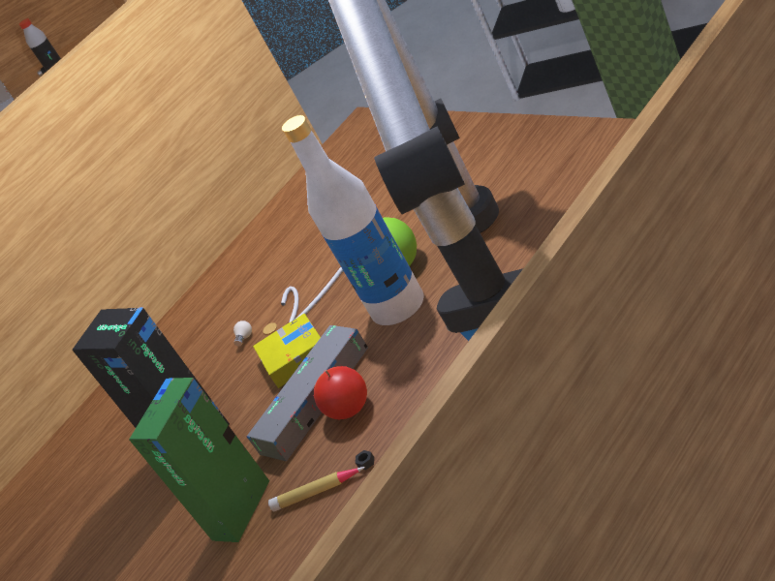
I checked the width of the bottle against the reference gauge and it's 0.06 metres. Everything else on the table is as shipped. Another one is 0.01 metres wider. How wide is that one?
0.07 metres.
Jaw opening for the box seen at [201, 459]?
About 0.08 metres.
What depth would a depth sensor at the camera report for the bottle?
About 1.21 metres.
